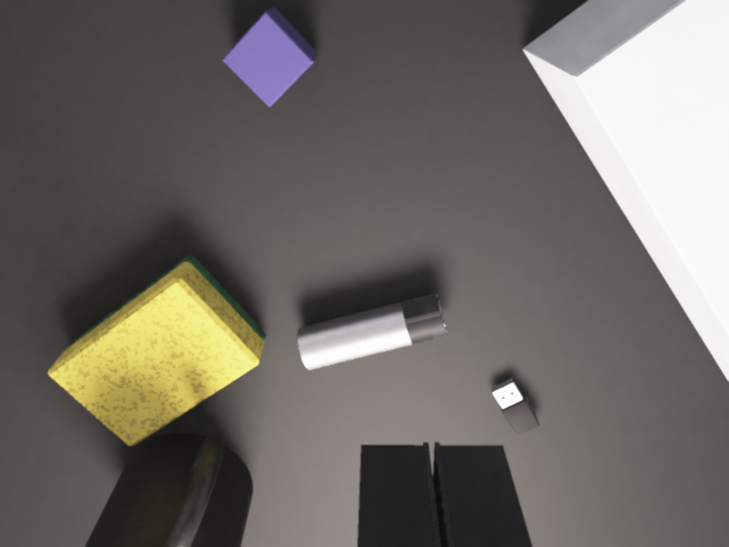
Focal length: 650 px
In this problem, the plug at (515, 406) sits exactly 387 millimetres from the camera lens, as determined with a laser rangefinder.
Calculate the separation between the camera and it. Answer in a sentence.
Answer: The plug at (515, 406) is at a depth of 387 millimetres.
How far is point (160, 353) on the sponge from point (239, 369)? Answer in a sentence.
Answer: Going straight from point (160, 353) on the sponge to point (239, 369) covers 43 millimetres.
